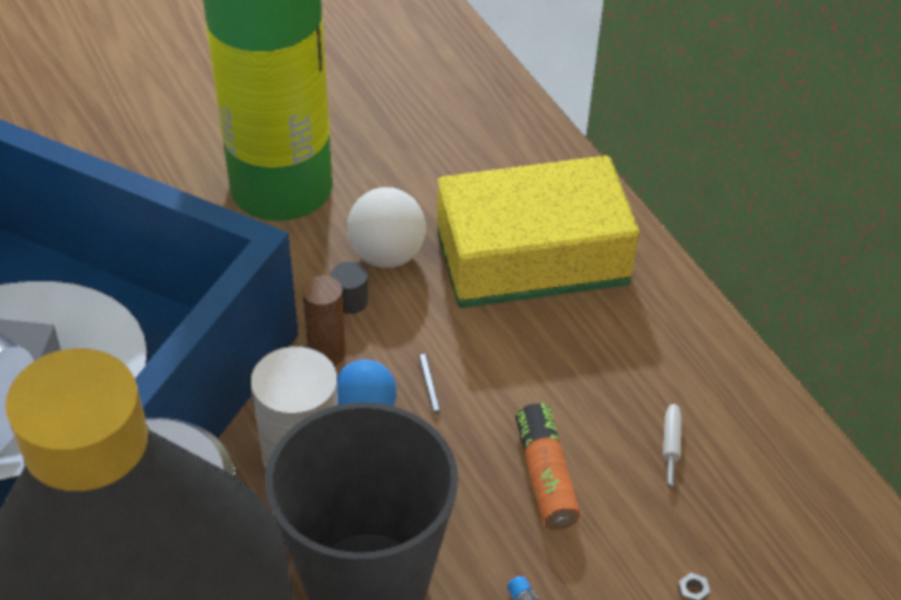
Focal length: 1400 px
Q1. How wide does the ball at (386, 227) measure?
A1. About 41 millimetres across.

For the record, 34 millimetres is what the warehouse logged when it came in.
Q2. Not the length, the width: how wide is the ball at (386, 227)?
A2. From what you told me, 34 millimetres.

